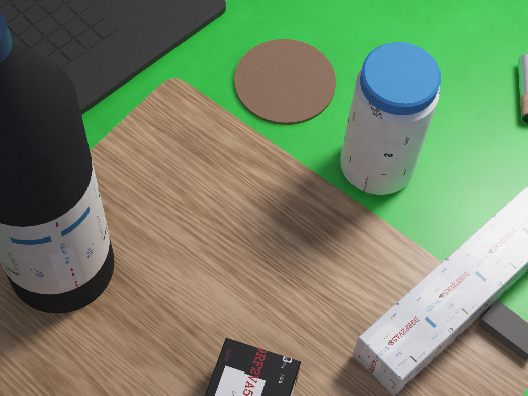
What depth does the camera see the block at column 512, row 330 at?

78.2 centimeters

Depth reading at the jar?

74.9 centimeters

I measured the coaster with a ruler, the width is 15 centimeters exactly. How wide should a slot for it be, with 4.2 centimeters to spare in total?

19.2 centimeters

